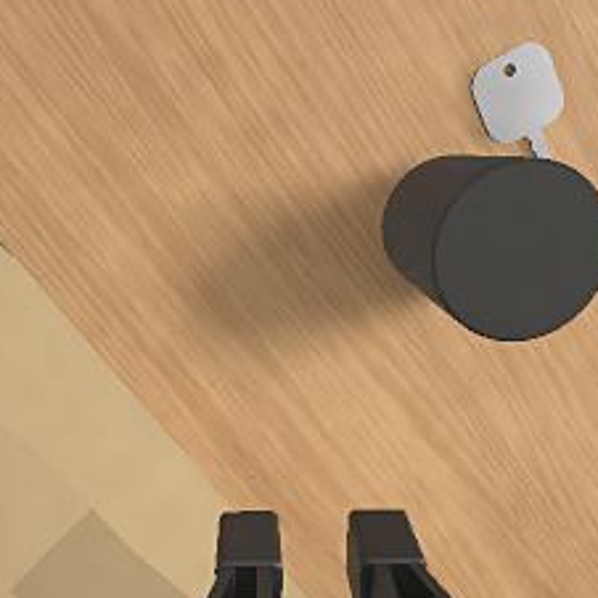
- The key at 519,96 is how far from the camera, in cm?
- 24.9 cm
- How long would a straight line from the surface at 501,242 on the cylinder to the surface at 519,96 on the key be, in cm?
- 8.5 cm
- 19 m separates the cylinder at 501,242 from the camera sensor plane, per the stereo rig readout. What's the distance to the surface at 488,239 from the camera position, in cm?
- 18.6 cm
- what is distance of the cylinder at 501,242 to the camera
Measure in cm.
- It looks closer to 18.6 cm, so I'd double-check that 19 m.
